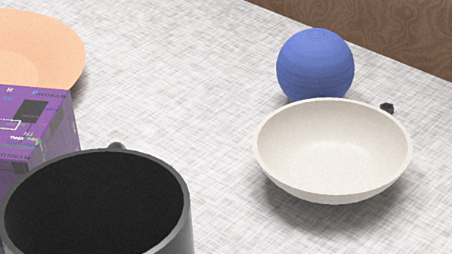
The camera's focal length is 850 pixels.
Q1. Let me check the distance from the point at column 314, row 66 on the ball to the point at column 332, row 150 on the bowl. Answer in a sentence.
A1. It comes to 2.3 inches.

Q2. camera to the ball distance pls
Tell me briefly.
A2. Estimated at 22.9 inches.

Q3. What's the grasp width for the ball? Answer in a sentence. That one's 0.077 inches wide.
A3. About 2.1 inches, going by the photo. Is 0.077 inches a typo?

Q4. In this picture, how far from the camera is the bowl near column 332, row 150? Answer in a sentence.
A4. The bowl near column 332, row 150 sits about 22.8 inches away.

